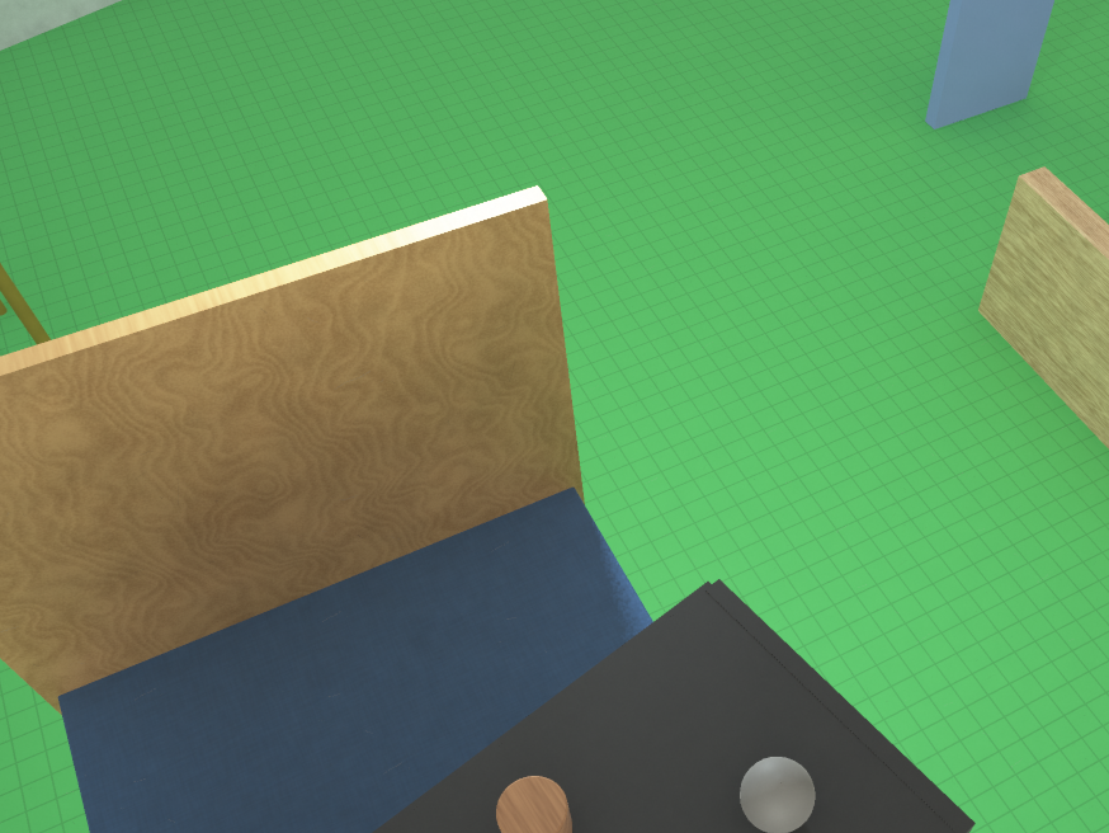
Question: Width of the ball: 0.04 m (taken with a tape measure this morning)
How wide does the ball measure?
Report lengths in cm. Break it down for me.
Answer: True size ≈ 4.0 cm (from the question)
So the width is 4.0 cm.
